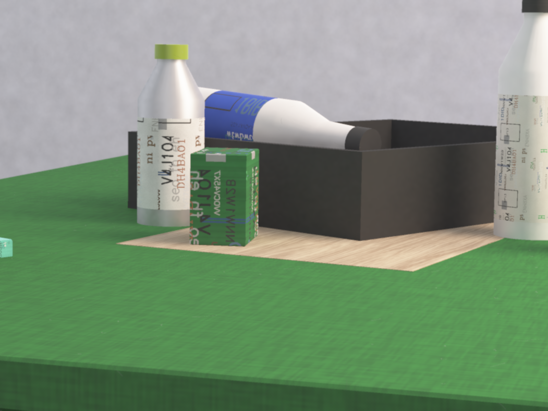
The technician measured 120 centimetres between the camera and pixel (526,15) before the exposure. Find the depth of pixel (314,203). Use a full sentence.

The z-distance from the camera to pixel (314,203) is 120.7 centimetres.

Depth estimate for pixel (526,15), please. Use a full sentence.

The range from the camera to pixel (526,15) is 120 centimetres.

